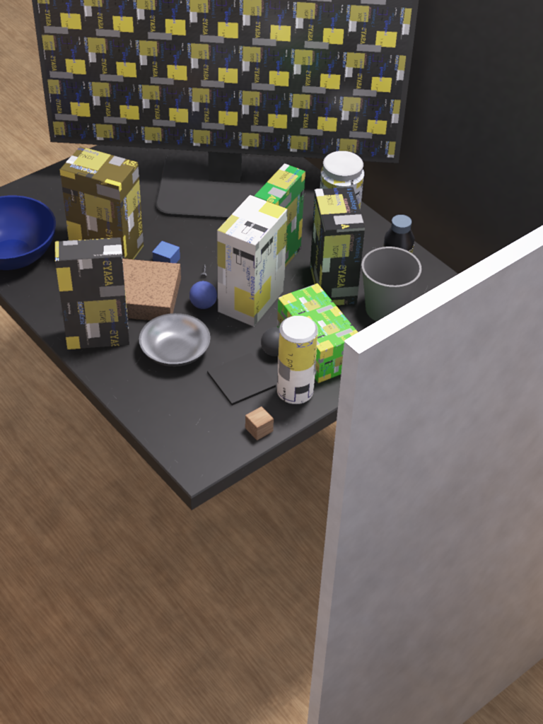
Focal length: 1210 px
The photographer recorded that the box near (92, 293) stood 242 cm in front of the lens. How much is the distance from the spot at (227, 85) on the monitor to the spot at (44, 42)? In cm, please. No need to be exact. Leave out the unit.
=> 41
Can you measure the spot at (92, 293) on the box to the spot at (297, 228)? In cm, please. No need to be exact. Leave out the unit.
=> 52
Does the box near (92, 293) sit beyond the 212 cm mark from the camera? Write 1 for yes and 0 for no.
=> 1
